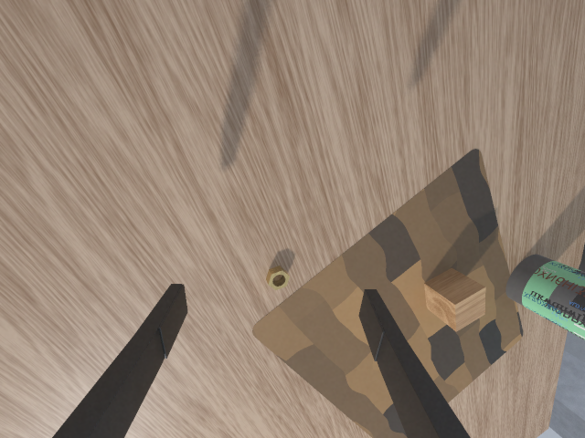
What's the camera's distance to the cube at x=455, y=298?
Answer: Looks like 0.201 metres.
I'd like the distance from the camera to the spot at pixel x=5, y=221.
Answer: I'd estimate 0.116 metres.
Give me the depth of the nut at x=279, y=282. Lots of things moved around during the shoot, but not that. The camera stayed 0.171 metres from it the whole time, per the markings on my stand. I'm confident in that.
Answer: 0.171 metres from the camera.
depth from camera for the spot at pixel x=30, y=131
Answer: The depth is 0.109 metres.
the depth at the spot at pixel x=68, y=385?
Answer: Depth: 0.15 metres.
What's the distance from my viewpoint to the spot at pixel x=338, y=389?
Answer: The depth is 0.233 metres.
